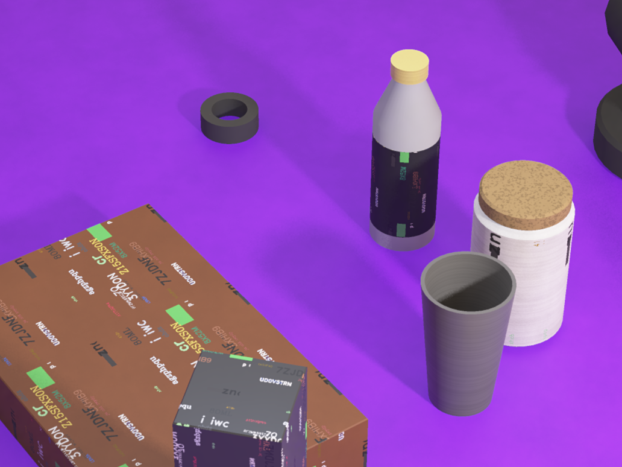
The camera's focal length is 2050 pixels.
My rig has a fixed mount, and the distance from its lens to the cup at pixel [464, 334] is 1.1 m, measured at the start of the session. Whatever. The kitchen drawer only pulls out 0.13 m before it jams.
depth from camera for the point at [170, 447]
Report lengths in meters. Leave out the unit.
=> 1.07
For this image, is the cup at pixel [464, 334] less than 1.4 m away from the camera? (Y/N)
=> Y
